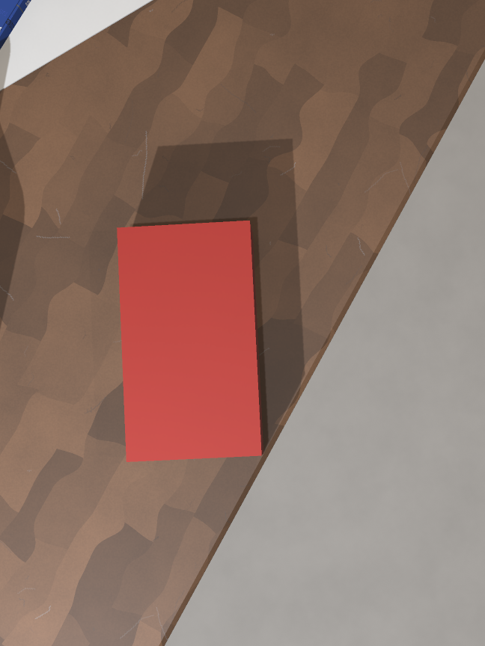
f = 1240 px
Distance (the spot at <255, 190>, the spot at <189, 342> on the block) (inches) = 3.1
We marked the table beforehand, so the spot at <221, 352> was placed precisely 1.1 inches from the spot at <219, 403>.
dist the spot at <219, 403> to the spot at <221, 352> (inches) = 1.1
